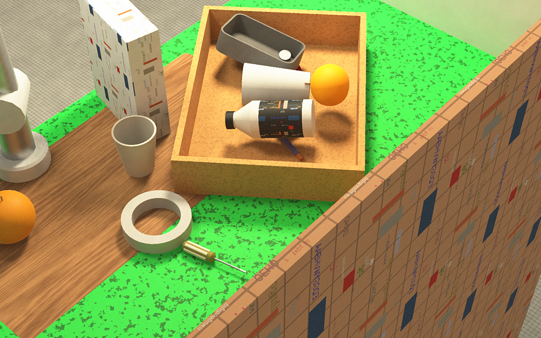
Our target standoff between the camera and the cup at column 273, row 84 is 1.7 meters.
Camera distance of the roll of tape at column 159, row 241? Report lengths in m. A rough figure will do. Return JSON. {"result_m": 1.4}
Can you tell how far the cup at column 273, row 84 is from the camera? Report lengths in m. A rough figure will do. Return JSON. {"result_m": 1.5}
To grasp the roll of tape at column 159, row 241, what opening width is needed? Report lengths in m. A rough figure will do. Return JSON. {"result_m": 0.1}
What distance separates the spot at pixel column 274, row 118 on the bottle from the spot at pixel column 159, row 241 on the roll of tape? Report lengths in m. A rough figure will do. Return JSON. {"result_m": 0.3}
